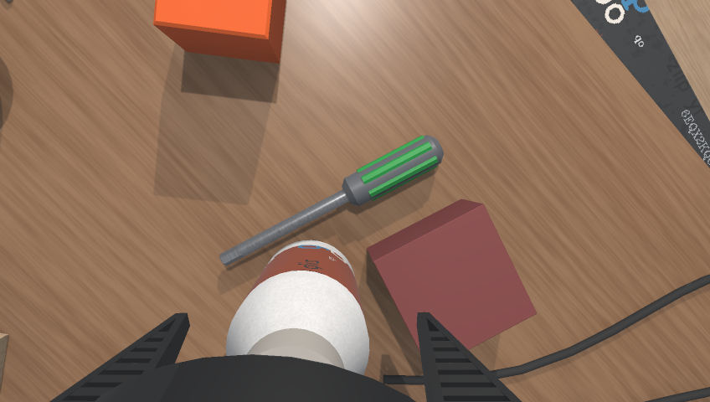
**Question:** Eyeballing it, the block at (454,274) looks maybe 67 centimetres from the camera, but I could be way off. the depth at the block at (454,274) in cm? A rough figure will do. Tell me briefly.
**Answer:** I'd say 20 centimetres.

